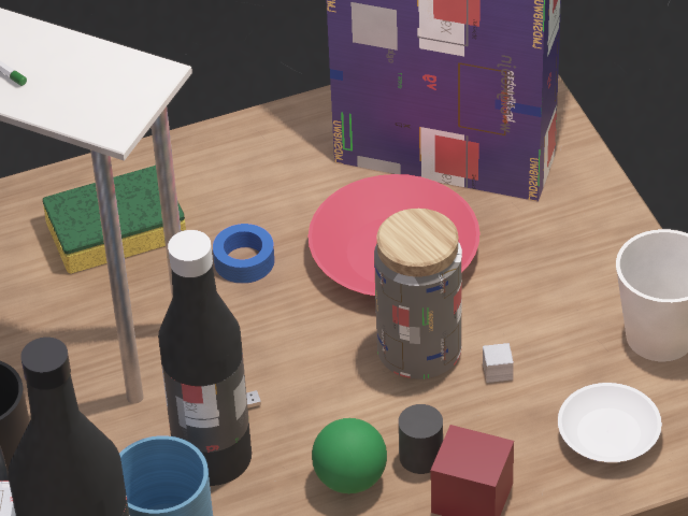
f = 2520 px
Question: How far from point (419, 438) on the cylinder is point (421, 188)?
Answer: about 0.29 m

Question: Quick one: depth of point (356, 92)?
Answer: about 2.08 m

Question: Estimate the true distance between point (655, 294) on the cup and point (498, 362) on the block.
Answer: about 0.15 m

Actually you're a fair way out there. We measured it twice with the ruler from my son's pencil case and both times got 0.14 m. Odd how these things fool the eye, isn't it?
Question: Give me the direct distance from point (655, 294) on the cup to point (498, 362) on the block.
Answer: 0.14 m

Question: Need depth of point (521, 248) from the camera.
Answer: about 1.99 m

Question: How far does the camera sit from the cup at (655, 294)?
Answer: about 1.93 m

